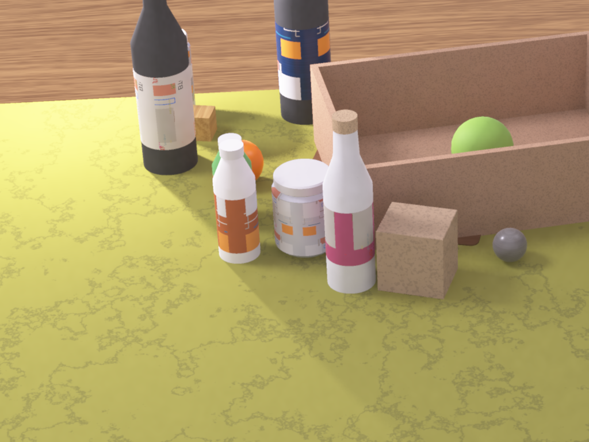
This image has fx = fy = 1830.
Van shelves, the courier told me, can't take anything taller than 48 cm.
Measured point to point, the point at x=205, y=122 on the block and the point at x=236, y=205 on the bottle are 33 cm apart.
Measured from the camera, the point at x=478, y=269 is 227 cm away.
